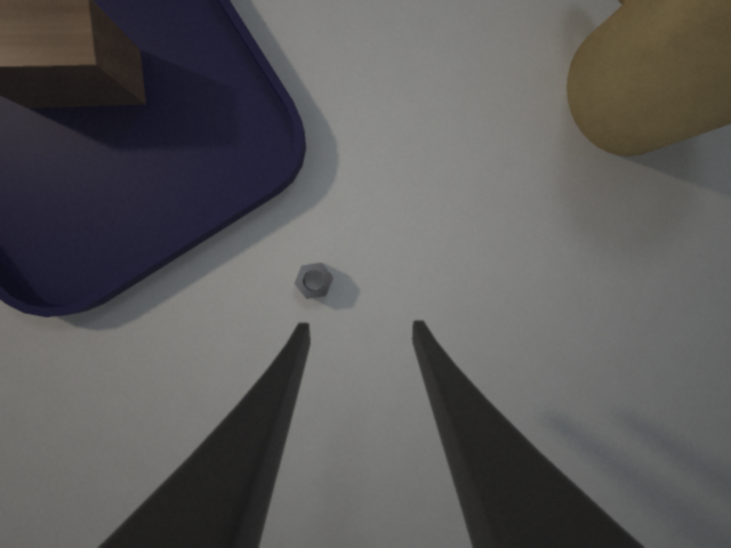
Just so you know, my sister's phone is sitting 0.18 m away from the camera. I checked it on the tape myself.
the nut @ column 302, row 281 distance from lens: 0.172 m.
